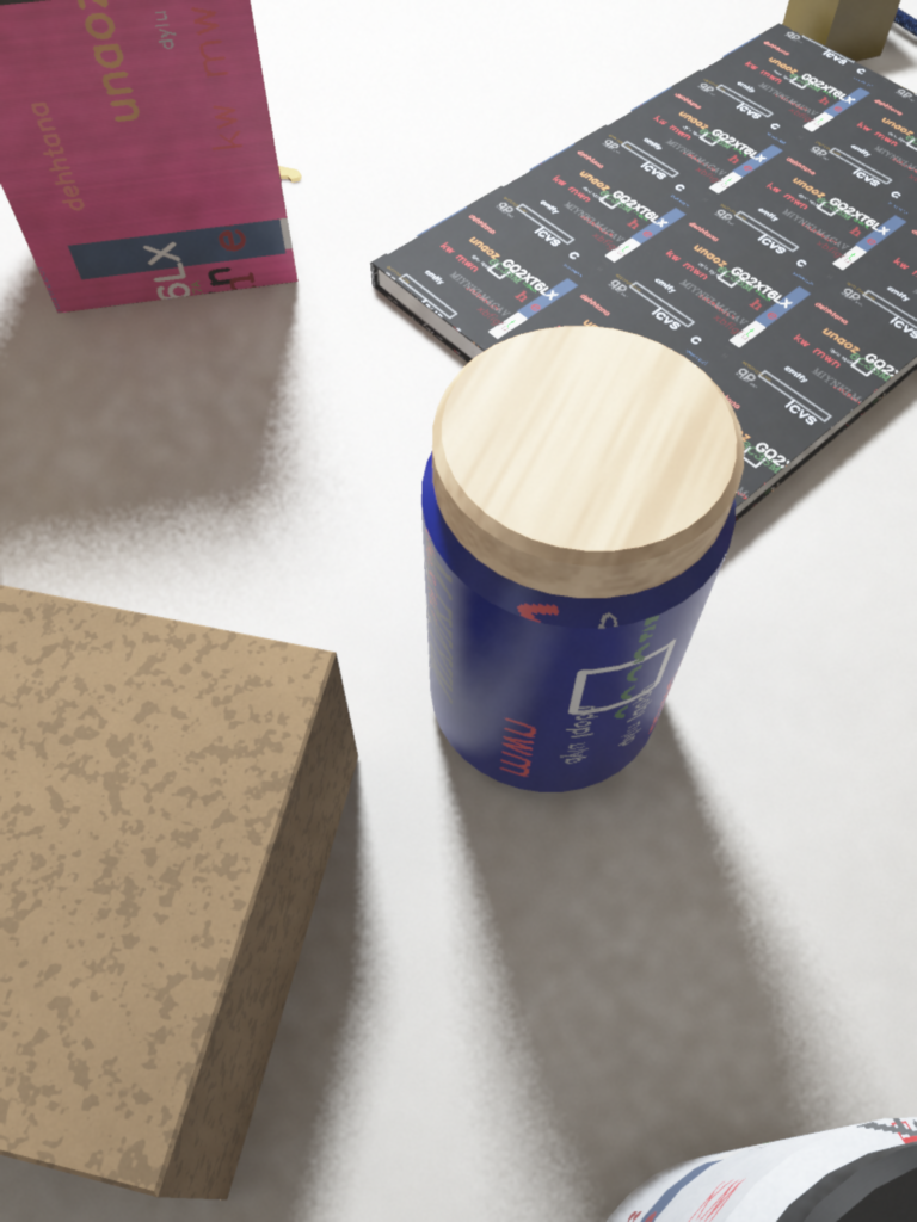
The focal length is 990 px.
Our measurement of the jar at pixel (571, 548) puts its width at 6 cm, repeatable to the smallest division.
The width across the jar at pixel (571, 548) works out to 6 cm.
